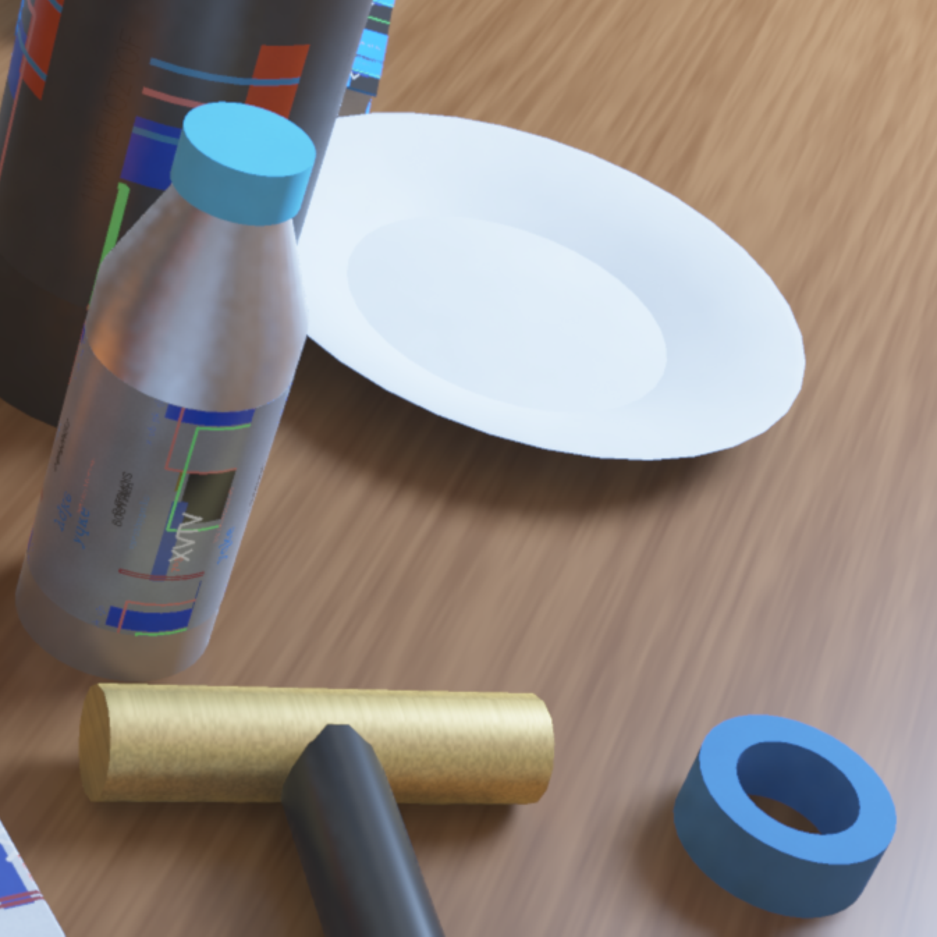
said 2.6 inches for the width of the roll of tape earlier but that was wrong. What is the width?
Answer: approx. 1.9 inches
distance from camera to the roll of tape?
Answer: approx. 24.1 inches
